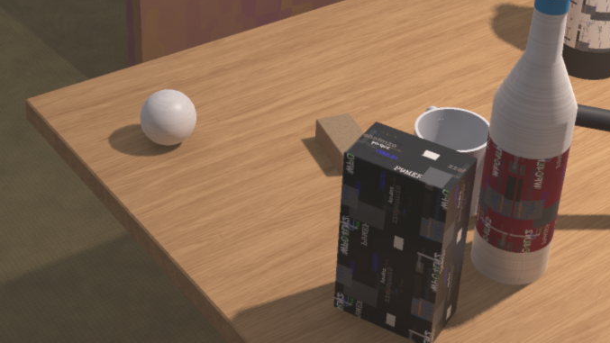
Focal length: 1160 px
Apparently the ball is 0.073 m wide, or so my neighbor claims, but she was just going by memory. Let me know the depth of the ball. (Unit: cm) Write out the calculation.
Real size ≈ 5.9 cm
Opposite edges: (140, 117), (195, 117)
Size in pixels = 195 − 140 = 55 px
Depth = focal length × real size / size in pixels = 1160 × 5.9 / 55 = 124.4 cm
